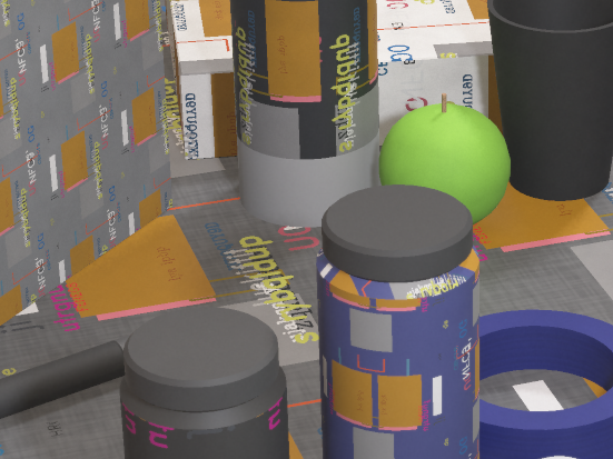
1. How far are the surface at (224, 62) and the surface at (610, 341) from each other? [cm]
32.6
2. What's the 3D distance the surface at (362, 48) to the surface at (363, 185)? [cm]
7.9
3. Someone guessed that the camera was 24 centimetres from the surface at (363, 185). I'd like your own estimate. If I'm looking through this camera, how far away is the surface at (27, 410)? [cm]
118.6
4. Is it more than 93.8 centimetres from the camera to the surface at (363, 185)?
yes
